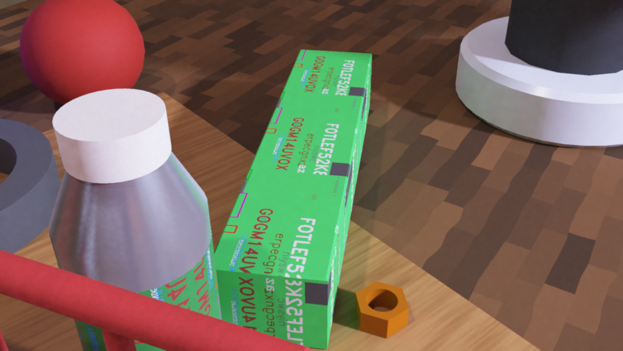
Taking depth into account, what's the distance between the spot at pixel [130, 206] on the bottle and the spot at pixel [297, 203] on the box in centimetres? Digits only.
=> 10.2
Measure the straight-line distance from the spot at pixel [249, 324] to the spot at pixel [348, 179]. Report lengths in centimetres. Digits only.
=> 7.8
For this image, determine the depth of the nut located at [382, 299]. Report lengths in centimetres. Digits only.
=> 26.8
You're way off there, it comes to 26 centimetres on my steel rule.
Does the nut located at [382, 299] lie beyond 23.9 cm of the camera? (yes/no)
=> Yes.
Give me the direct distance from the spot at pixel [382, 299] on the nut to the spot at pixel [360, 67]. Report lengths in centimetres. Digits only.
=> 15.3
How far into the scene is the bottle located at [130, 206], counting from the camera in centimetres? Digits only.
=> 17.1
